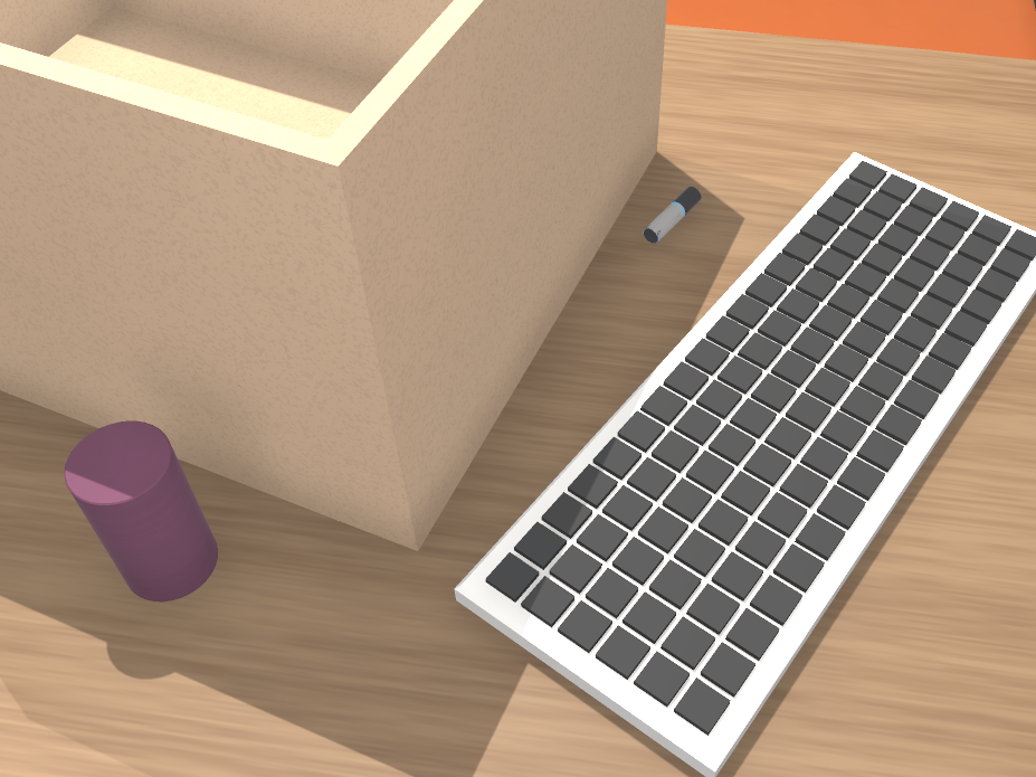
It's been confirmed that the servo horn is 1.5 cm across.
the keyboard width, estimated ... 13 cm.
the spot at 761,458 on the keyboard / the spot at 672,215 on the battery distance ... 17.4 cm.
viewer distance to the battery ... 63.1 cm.
